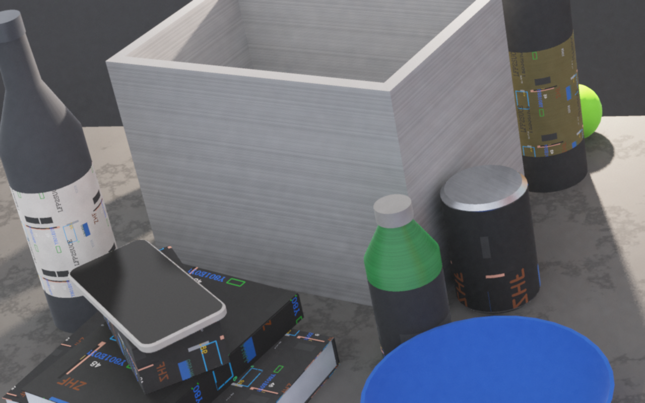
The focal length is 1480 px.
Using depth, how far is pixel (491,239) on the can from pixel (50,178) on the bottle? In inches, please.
15.1in.
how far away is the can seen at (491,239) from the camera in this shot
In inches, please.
48.4in.
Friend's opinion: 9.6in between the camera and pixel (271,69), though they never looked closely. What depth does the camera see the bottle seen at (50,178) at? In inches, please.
50.6in.
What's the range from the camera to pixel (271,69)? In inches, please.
58.9in.
